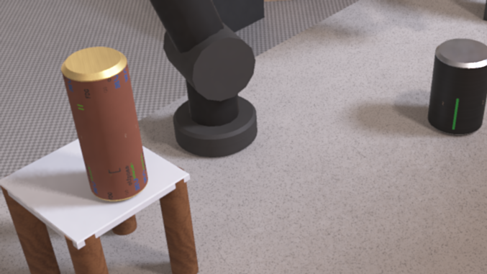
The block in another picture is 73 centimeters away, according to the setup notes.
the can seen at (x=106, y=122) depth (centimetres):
60
